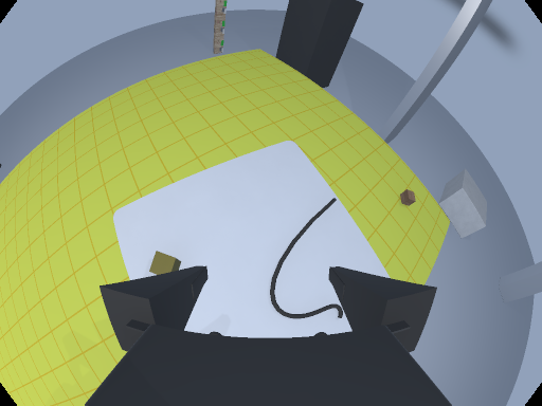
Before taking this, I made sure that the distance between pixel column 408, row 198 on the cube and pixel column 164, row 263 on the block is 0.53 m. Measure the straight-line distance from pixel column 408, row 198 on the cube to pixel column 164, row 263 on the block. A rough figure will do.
Pixel column 408, row 198 on the cube and pixel column 164, row 263 on the block are 0.53 m apart.
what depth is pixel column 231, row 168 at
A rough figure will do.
The camera is separated from pixel column 231, row 168 by 0.39 m.
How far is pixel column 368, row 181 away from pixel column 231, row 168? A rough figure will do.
The Euclidean distance from pixel column 368, row 181 to pixel column 231, row 168 measures 0.32 m.
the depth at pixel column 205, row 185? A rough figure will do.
The depth at pixel column 205, row 185 is 0.37 m.
